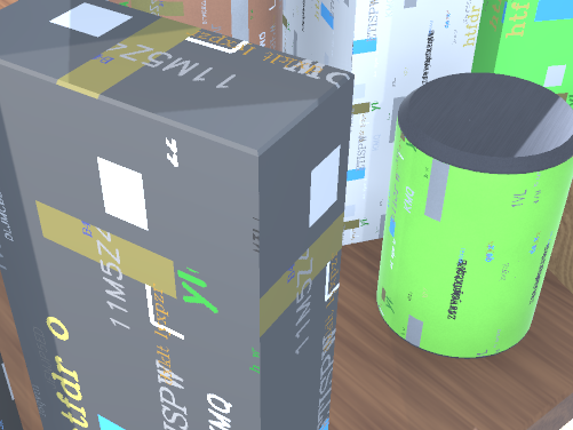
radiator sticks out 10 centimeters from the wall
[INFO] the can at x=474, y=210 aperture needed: 7 centimeters
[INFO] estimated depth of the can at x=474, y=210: 34 centimeters
